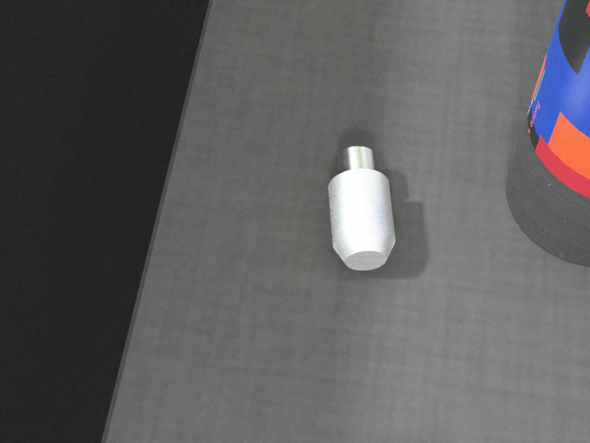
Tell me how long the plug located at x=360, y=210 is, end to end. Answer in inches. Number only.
1.8
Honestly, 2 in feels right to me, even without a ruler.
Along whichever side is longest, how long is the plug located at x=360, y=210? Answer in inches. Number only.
1.8
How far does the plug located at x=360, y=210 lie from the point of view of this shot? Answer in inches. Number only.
13.3
